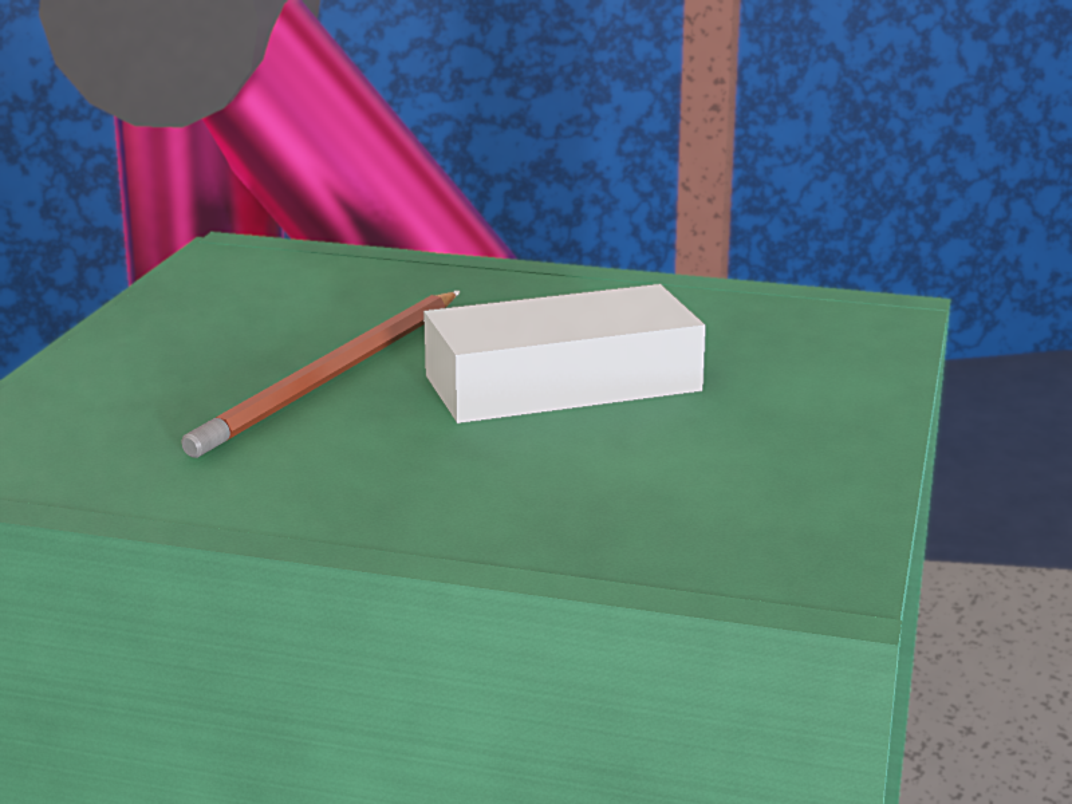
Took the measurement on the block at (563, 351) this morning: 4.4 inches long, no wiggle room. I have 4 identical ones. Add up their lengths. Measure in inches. 17.6
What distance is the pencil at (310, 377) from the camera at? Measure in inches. 27.7
